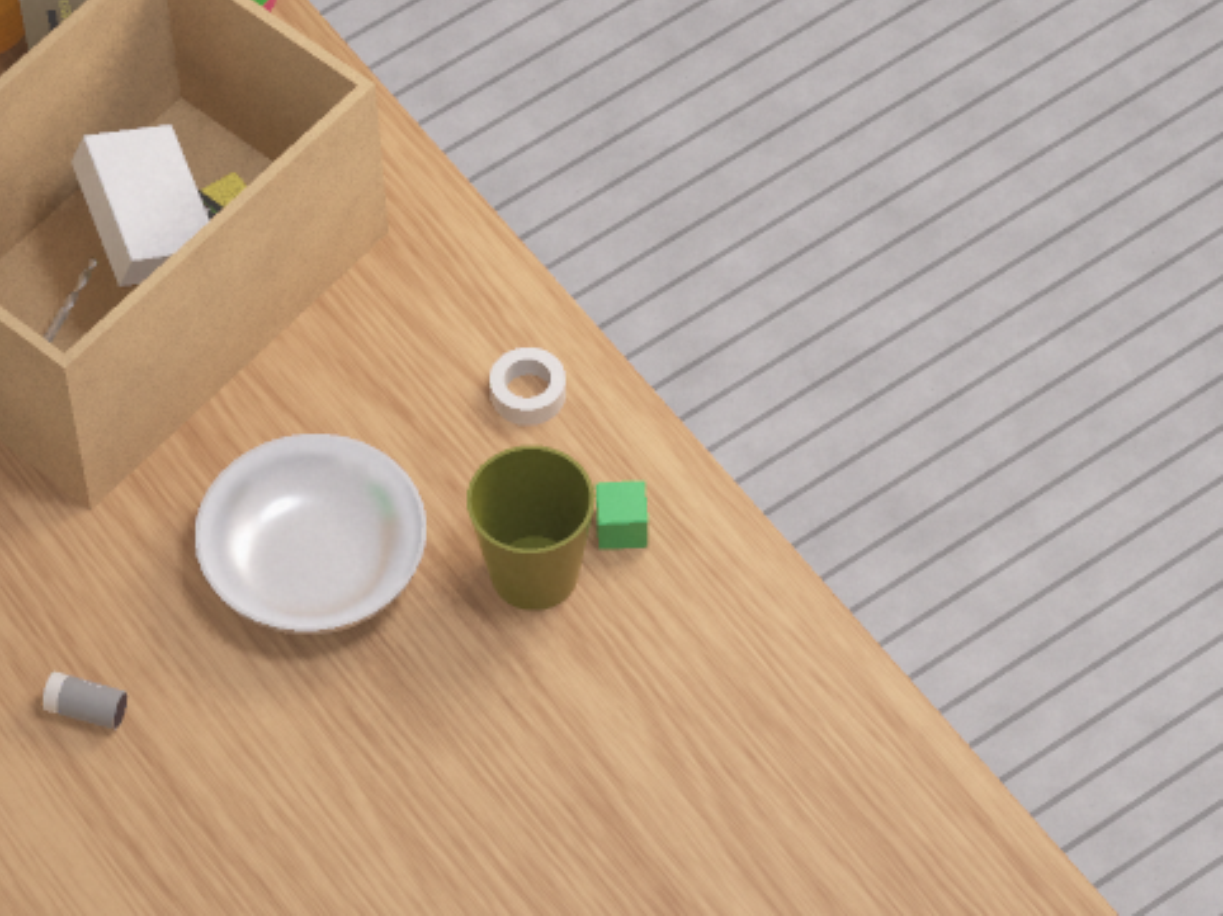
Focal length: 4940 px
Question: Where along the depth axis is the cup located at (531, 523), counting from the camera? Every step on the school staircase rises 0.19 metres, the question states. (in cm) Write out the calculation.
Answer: Actual size: about 10.9 cm
Endpoints: (530, 445), (530, 610)
Apparent size = 610 - 445 = 165 px
Distance = focal length * actual size / apparent size = 4940 * 10.9 / 165 = 326.3 cm
